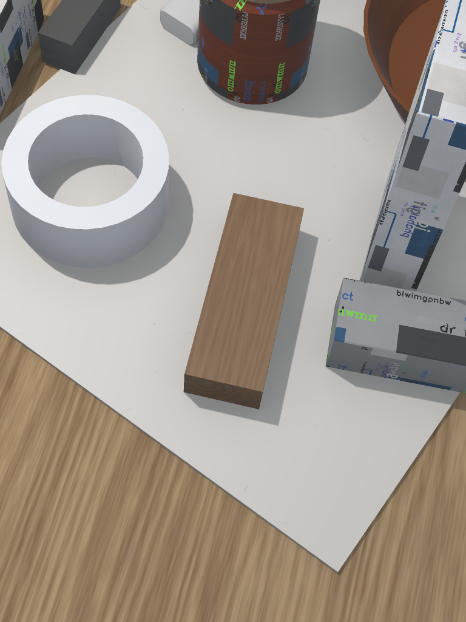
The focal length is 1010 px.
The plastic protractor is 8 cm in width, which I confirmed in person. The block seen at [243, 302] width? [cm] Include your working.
Distance from the camera ≈ 64.7 cm
Edges: (206, 291), (281, 308)
Span in the image = √((281 − 206)² + (308 − 291)²) = 77 px
Actual span = distance from the camera × span in the image ÷ focal length = 64.7 × 77 ÷ 1010 = 4.9 cm
